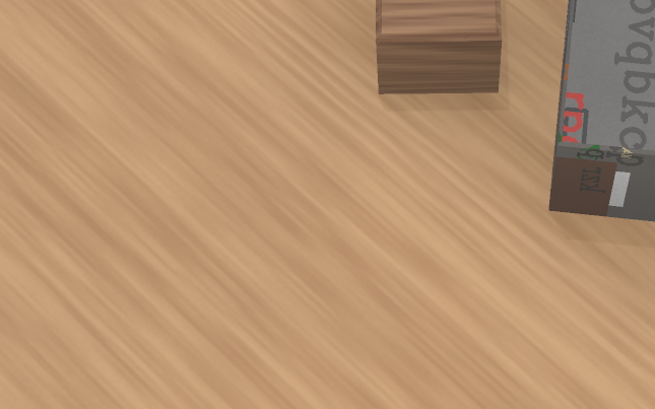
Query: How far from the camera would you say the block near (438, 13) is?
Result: 445 millimetres.
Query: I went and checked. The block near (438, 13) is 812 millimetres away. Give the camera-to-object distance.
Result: 812 millimetres.
